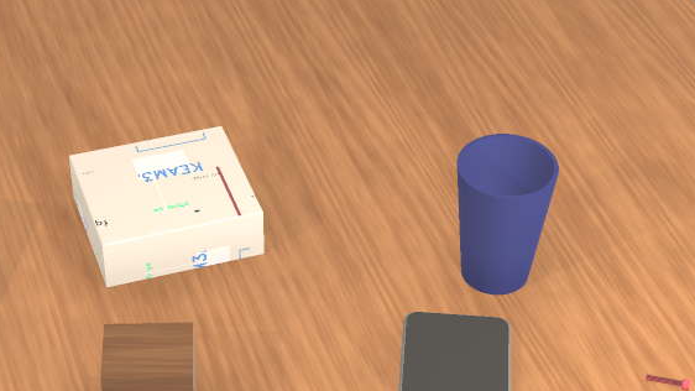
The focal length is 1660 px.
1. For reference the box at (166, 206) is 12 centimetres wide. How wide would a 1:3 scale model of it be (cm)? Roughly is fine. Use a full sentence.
That comes to 4 centimetres.
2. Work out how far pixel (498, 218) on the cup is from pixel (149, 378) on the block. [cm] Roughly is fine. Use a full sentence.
Going straight from pixel (498, 218) on the cup to pixel (149, 378) on the block covers 26 centimetres.
